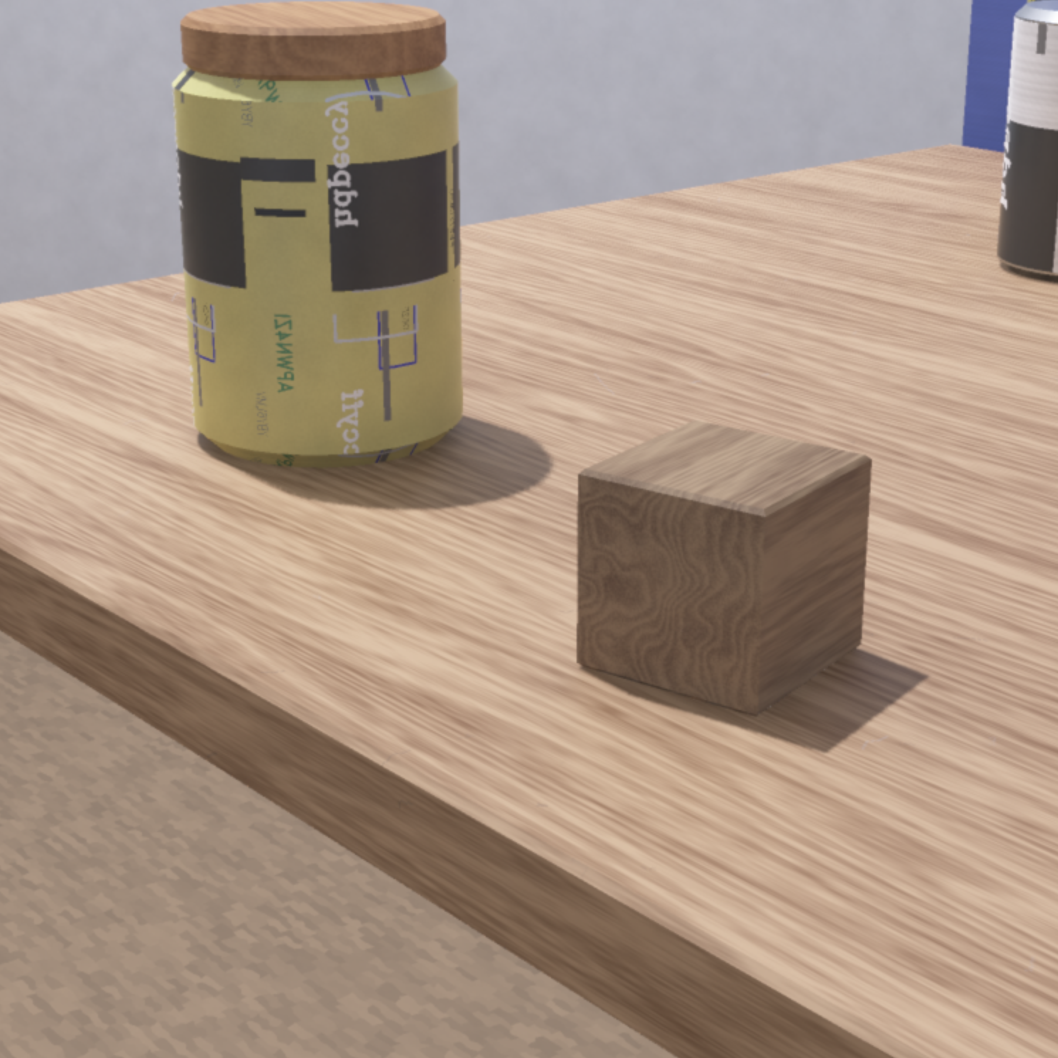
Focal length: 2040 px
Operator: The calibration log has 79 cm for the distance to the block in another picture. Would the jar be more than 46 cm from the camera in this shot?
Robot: Yes
